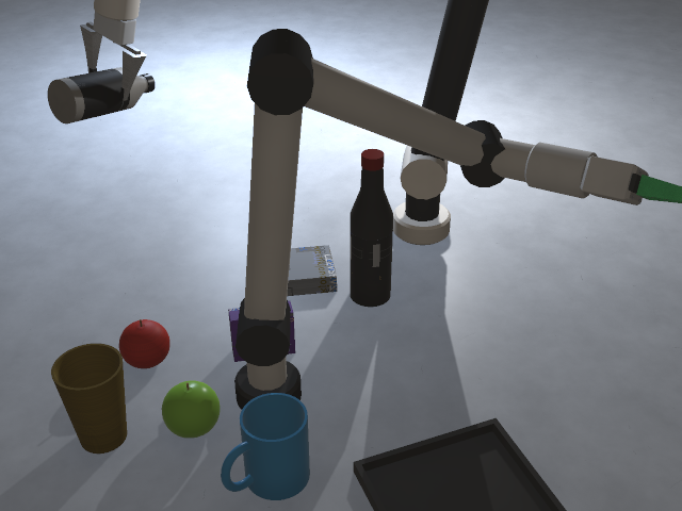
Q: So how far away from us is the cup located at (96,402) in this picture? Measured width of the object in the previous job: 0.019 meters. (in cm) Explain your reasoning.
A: Actual size: about 6.6 cm
Opposite edges: (62, 400), (124, 396)
Size in pixels = sqrt((124 - 62)^2 + (400 - 396)^2) = 62 px
Focal length: about 830 px
Distance from the camera = focal length * actual size / size in pixels = 830 * 6.6 / 62 = 88.4 cm
